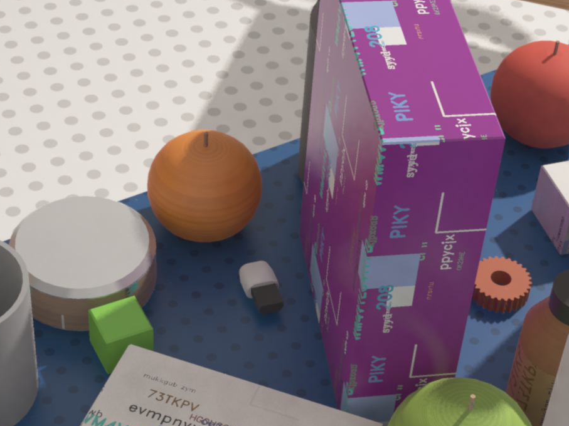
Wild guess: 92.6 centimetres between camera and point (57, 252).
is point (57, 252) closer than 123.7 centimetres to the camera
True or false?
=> true
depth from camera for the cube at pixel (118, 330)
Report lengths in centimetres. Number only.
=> 79.3
